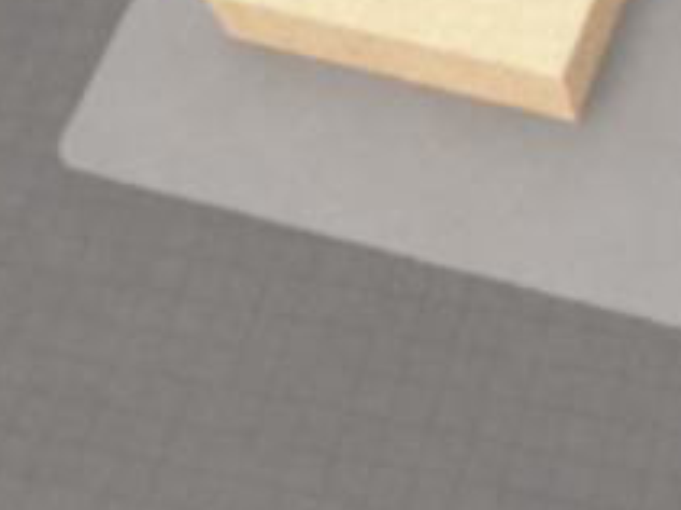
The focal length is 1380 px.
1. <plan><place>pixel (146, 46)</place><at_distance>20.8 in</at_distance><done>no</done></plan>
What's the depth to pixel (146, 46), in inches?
About 18.6 in.
